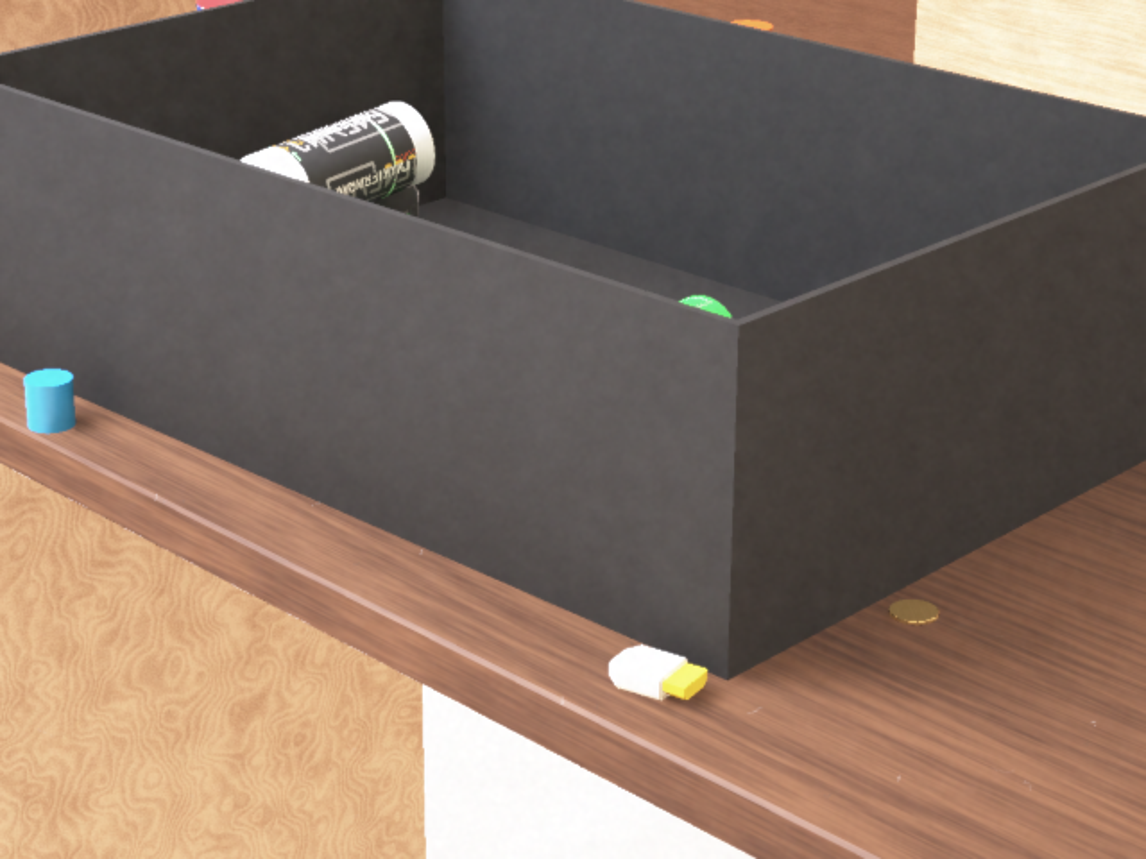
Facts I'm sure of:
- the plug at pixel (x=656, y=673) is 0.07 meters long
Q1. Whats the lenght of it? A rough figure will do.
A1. 0.07 meters

